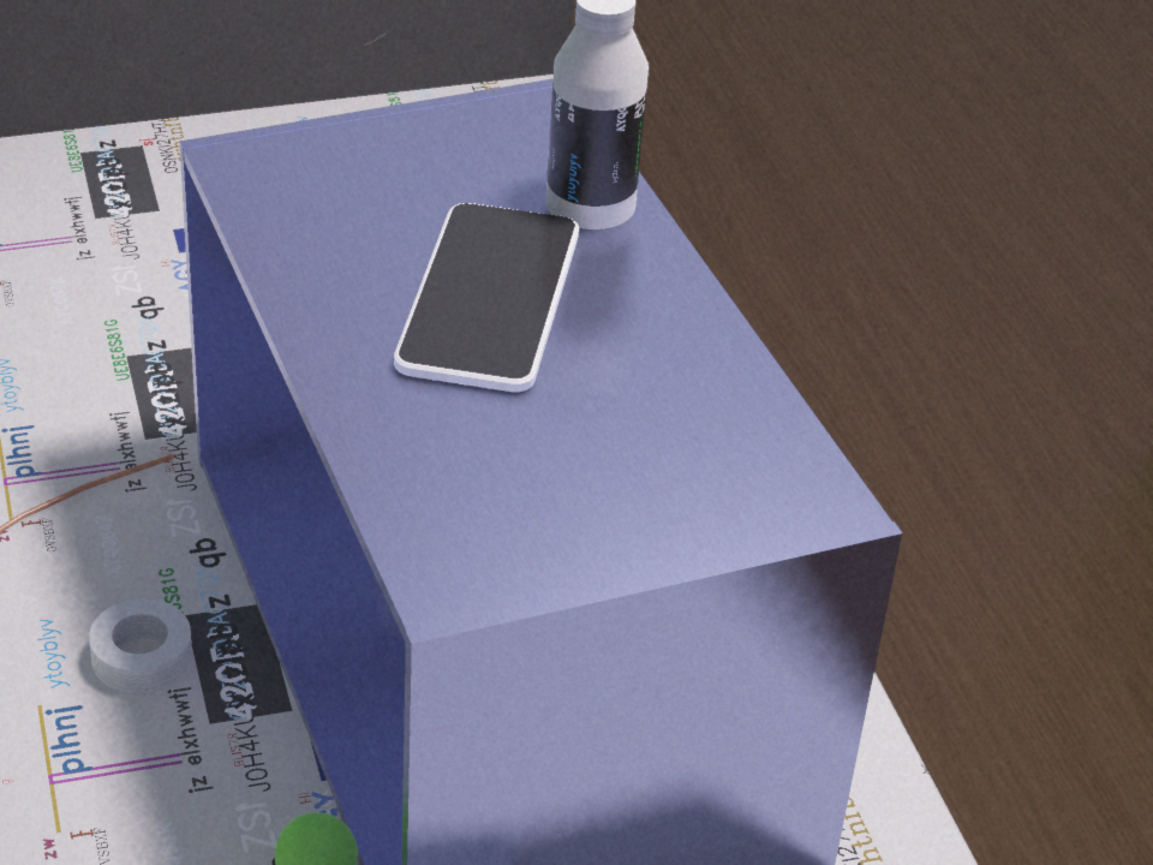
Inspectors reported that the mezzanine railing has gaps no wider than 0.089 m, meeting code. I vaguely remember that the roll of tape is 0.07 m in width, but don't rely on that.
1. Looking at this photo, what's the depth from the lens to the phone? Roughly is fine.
1.19 m.
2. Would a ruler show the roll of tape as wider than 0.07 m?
Nope.
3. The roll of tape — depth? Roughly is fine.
1.31 m.
